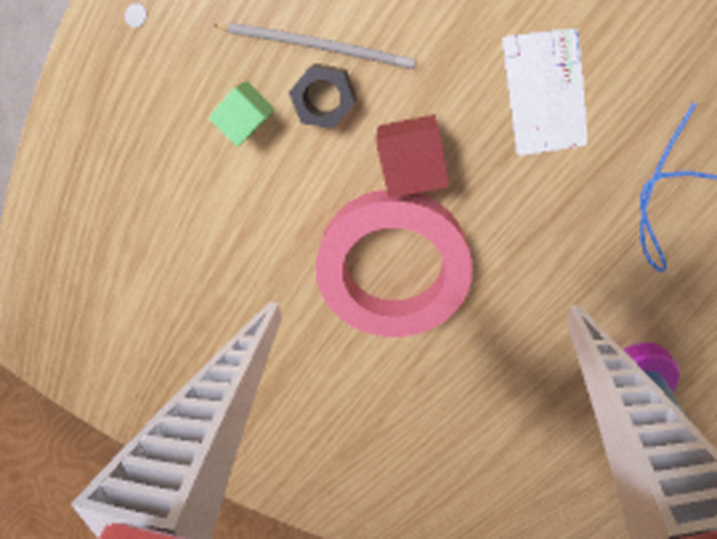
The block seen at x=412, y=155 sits 306 mm from the camera.
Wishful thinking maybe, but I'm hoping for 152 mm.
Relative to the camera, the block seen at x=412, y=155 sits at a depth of 306 mm.
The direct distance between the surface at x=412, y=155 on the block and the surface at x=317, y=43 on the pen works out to 99 mm.
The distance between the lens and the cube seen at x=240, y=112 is 311 mm.
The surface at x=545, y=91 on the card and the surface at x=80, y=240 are 402 mm apart.
